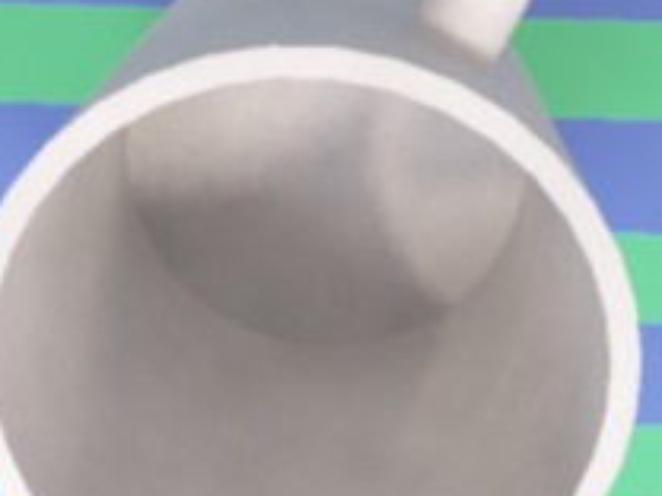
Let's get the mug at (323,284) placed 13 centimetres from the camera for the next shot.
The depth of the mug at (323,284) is 22.5 centimetres.
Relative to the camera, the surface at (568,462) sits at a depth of 15 centimetres.
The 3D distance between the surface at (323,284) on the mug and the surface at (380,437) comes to 3.8 centimetres.
